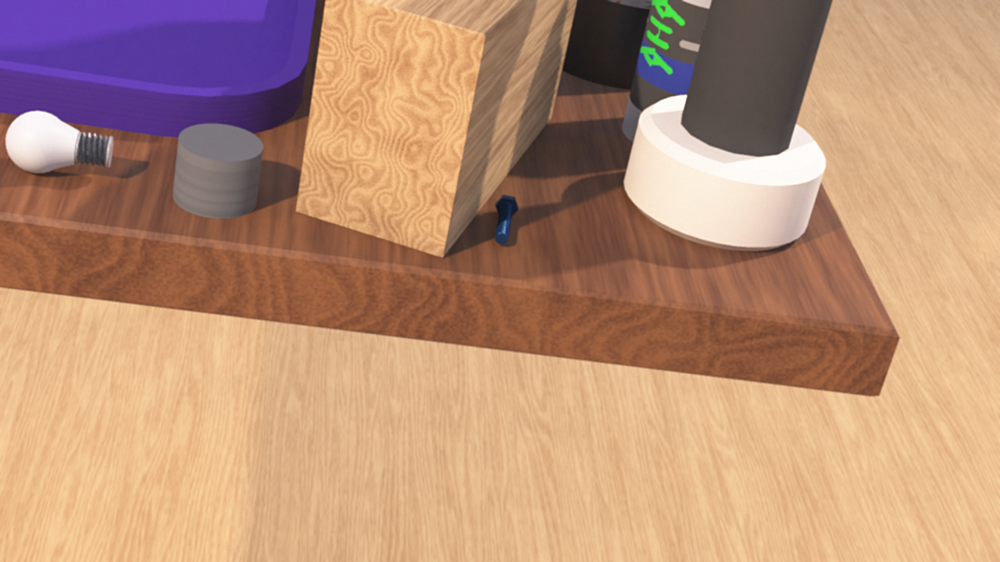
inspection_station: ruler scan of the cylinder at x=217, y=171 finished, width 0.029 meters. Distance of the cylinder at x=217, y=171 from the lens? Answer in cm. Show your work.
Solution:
True span ≈ 2.9 cm (as stated)
Edges: (176, 166), (258, 175)
Span in pixels = √((258 − 176)² + (175 − 166)²) = 82 px
Focal length ≈ 1680 px
Distance = focal length × true span / span in pixels = 1680 × 2.9 / 82 = 59.4 cm
